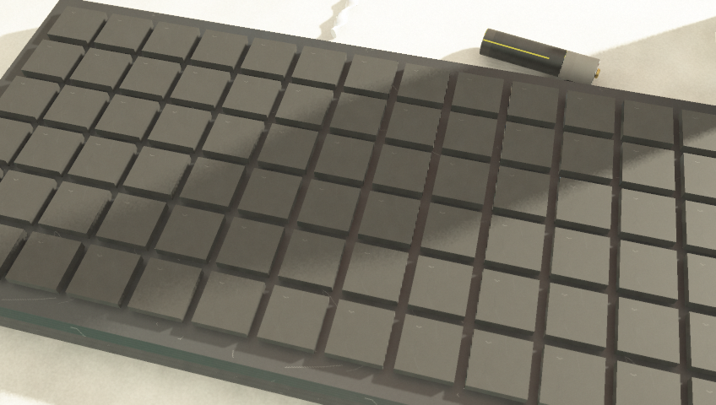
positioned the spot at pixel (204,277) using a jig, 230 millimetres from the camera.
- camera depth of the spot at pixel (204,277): 230 millimetres
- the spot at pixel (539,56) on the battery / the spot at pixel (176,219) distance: 175 millimetres
